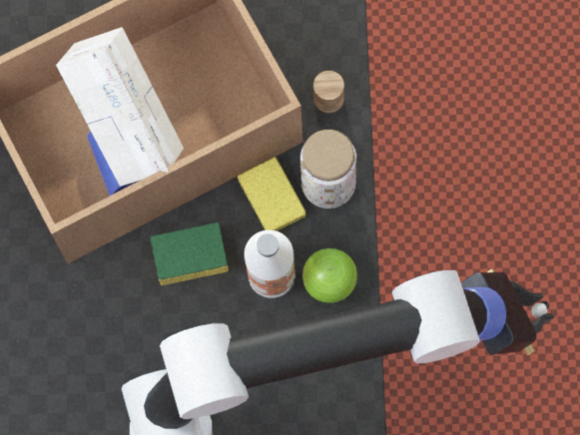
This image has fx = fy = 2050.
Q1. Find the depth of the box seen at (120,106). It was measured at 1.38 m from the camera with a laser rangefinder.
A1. 1.38 m

